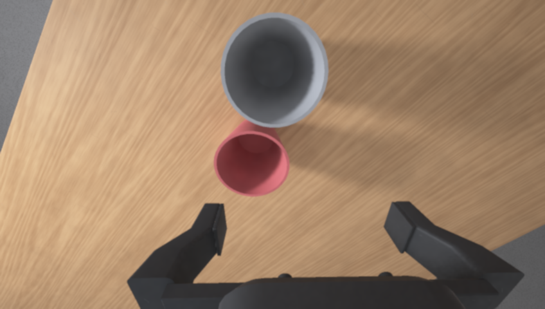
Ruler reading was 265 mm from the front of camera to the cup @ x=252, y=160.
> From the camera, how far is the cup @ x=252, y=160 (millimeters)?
265
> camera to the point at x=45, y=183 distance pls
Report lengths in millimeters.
302
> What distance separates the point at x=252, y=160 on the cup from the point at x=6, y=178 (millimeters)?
356
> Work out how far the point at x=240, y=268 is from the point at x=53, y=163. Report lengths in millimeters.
334
